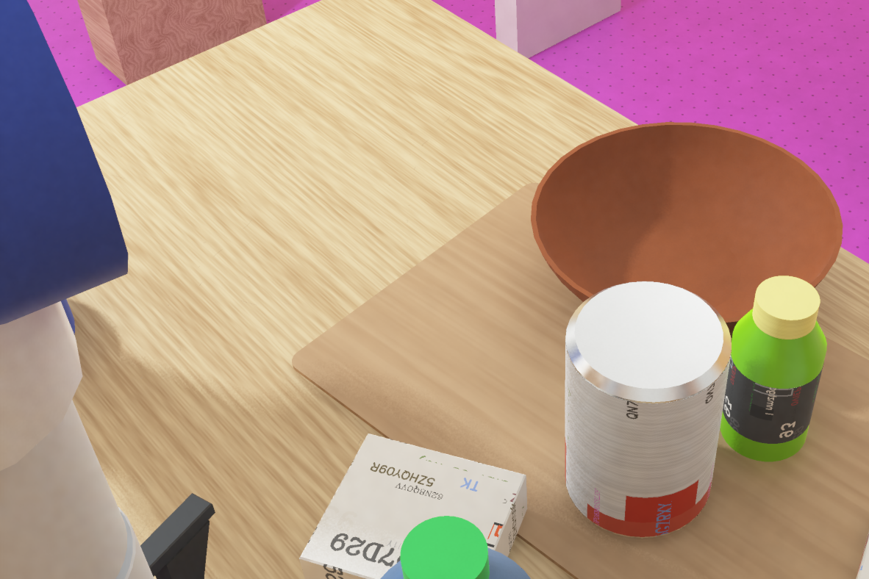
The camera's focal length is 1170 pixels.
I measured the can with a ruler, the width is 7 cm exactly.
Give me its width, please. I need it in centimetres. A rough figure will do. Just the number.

7

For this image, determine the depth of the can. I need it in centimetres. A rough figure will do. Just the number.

49

